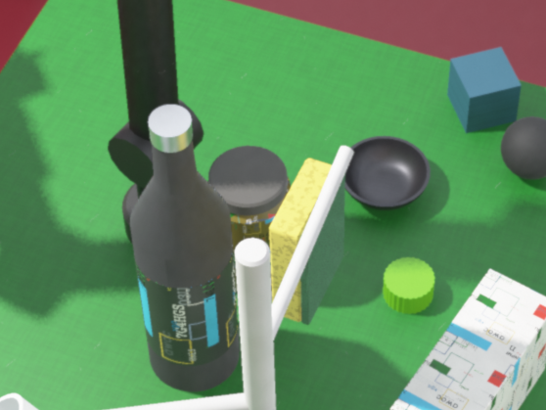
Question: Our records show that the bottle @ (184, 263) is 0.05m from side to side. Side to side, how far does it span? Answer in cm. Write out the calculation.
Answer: Actual size: about 5.0 cm (as stated)
So the width is 5.0 cm.
